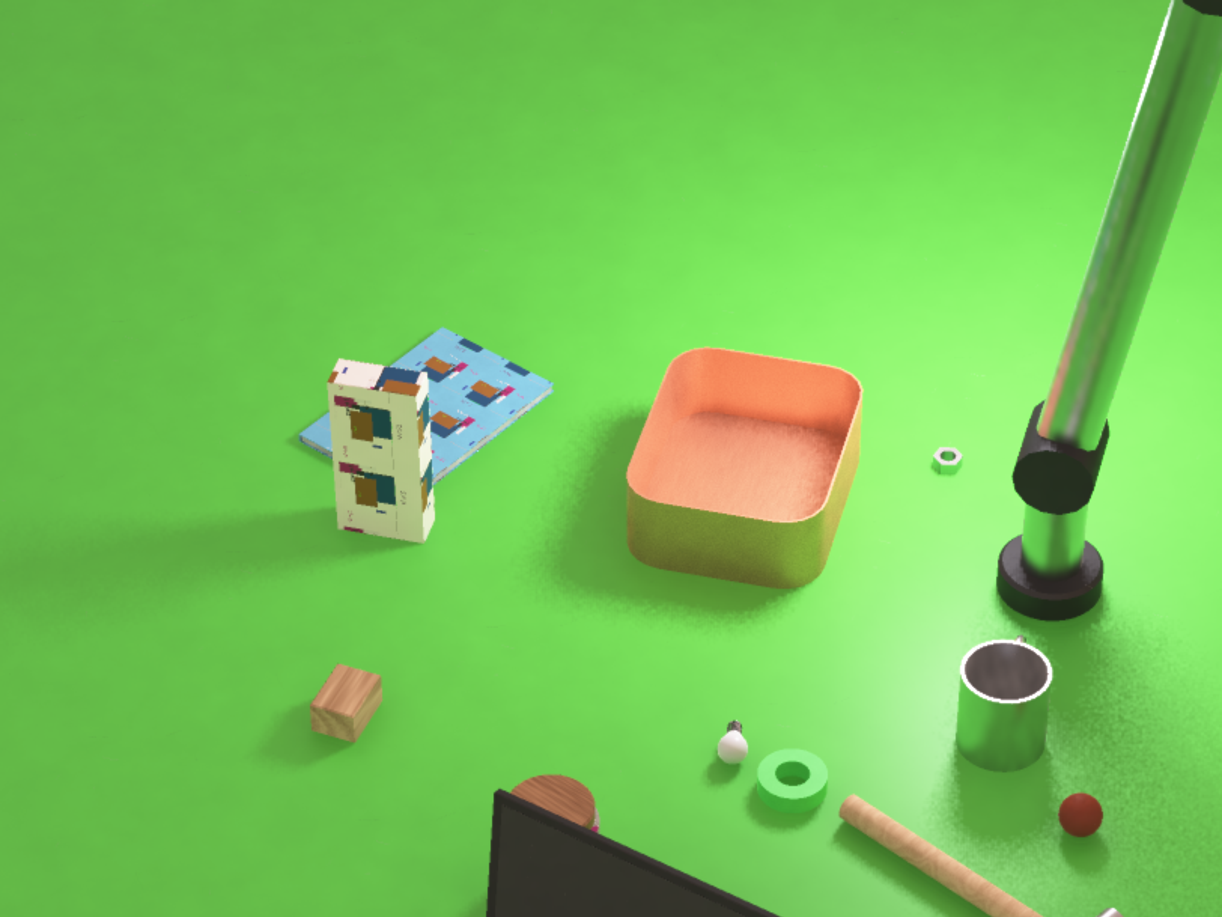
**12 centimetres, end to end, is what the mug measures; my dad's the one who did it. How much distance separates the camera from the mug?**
approximately 342 centimetres

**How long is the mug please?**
12 centimetres

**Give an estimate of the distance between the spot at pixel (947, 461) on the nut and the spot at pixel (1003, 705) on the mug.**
approximately 43 centimetres

